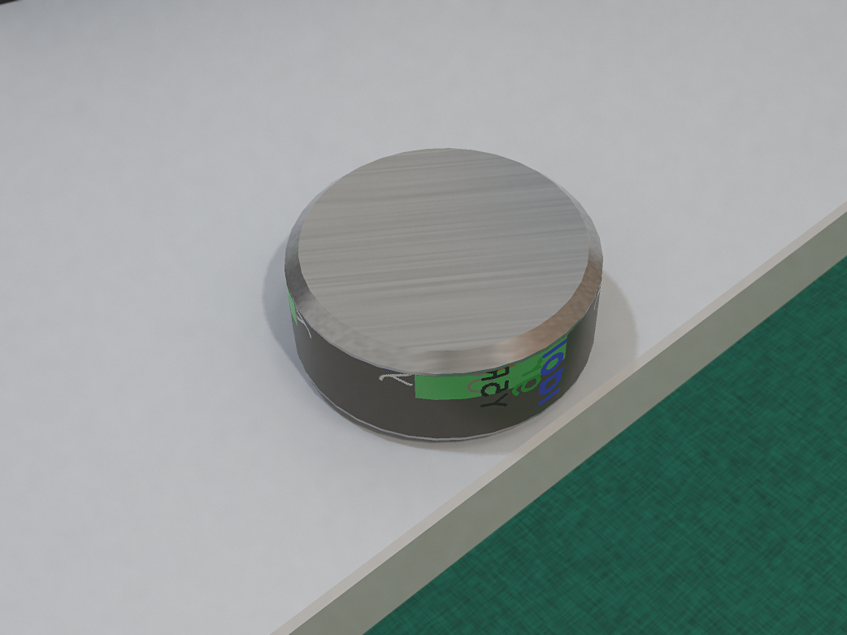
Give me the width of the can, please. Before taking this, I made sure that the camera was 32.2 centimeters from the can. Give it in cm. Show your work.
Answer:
Distance from the camera ~ 32.2 cm (your figure)
Edge pixels: (288, 294), (599, 294)
Size in the image = 599 - 288 = 311 px
Focal length ~ 1240 px
Physical size = distance from the camera * size in the image / focal length = 32.2 * 311 / 1240 = 8.1 cm
